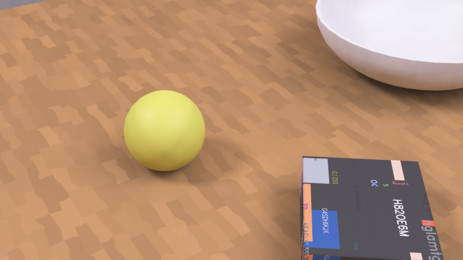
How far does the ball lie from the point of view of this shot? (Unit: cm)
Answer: 43.5 centimeters.
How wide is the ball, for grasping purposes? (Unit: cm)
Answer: 5.5 centimeters.
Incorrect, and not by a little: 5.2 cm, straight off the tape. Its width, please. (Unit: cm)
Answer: 5.2 centimeters.
